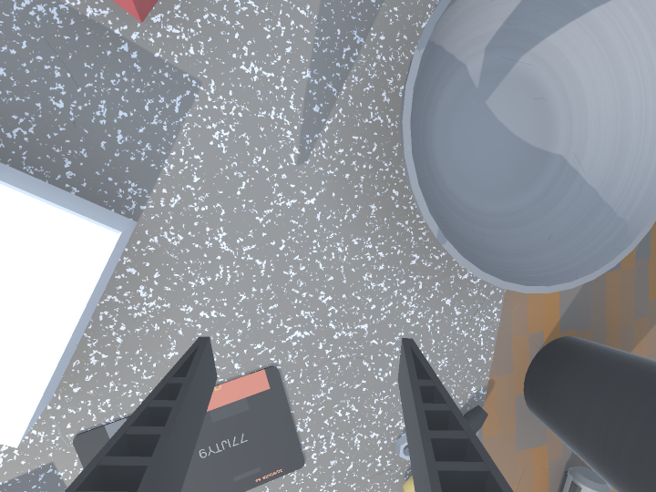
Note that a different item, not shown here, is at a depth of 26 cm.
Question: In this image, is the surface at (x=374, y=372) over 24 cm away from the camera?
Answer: Nope

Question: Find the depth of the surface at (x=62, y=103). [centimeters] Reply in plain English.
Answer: Estimated at 15 cm.

